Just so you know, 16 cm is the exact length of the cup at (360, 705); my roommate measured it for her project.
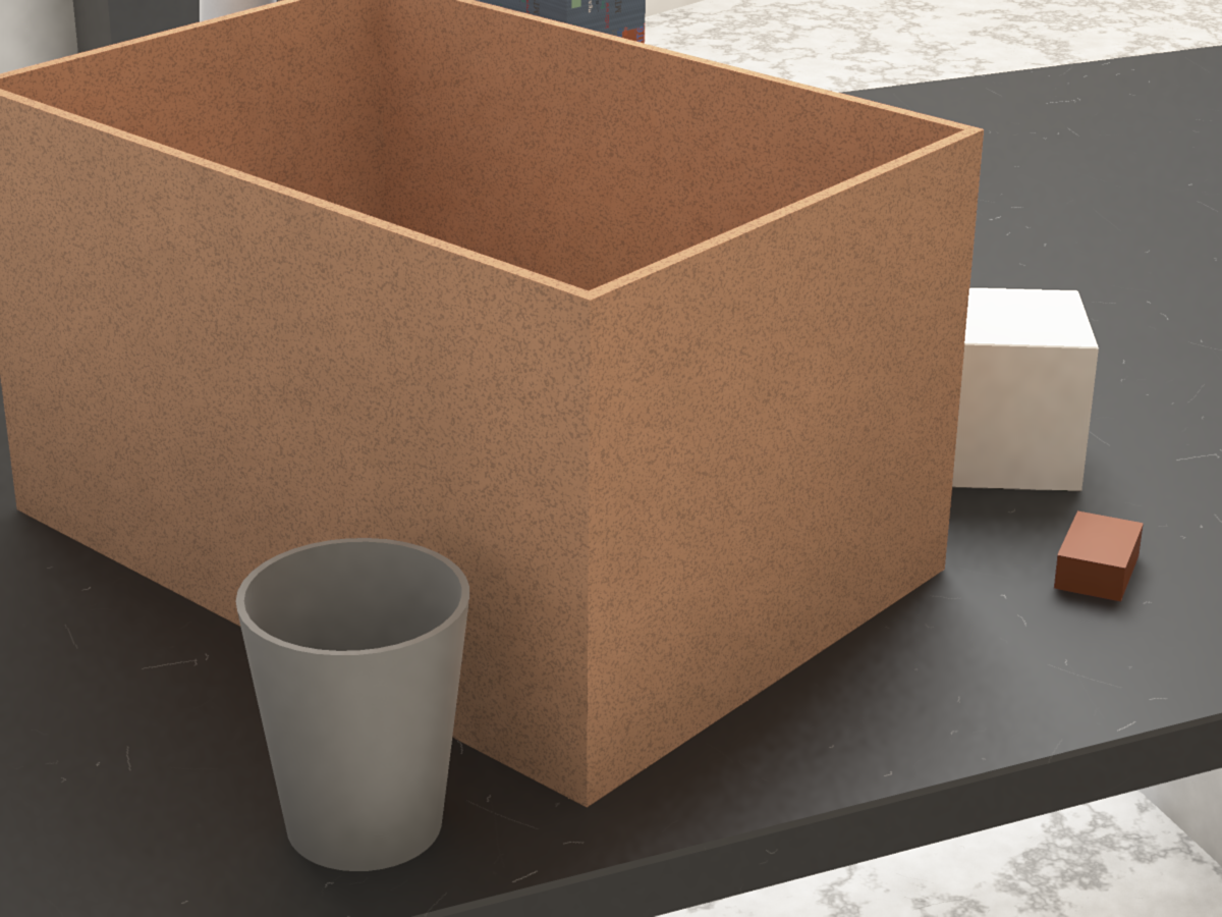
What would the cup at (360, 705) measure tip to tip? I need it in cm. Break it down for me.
Real span ≈ 16.0 cm (your figure)
So the length is 16.0 cm.
